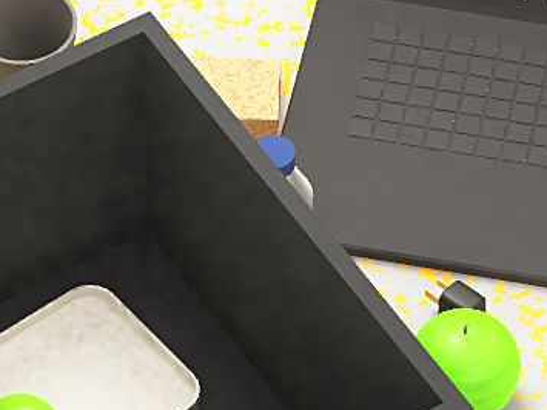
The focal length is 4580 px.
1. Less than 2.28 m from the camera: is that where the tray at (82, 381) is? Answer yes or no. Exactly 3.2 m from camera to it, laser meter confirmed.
no
